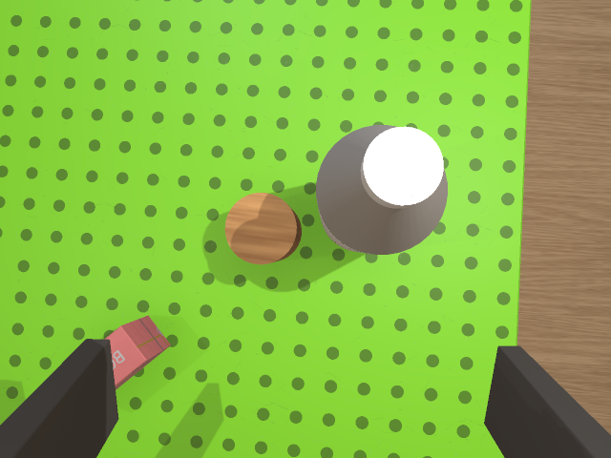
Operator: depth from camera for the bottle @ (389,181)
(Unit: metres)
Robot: ~0.156 m.
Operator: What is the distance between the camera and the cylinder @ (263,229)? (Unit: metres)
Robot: ~0.307 m.
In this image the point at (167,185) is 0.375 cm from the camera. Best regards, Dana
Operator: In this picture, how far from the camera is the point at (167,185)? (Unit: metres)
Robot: That 0.375 cm doesn't fit this picture. I'd estimate 0.375 m.
